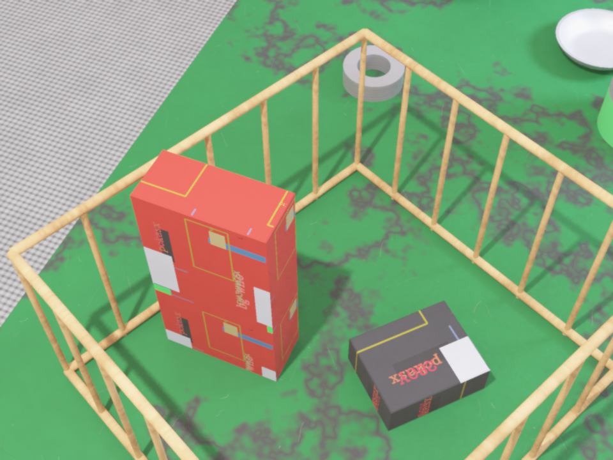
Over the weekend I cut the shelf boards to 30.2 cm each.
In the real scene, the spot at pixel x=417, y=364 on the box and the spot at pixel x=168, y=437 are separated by 22.2 cm, point to point.
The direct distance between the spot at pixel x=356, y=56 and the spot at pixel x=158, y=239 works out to 35.3 cm.
